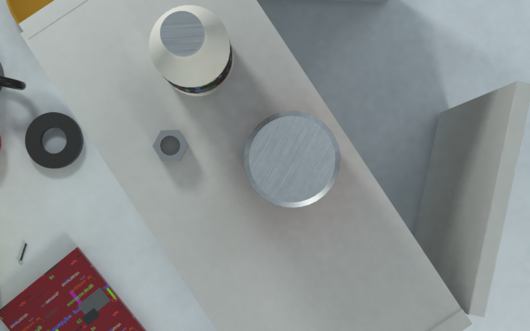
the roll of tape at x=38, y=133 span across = 0.07 m.
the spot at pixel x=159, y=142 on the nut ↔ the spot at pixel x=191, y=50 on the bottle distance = 0.228 m.
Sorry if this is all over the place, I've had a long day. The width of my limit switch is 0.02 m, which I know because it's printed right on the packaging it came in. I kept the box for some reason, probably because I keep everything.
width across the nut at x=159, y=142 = 0.03 m.
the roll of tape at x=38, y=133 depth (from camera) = 1.806 m.
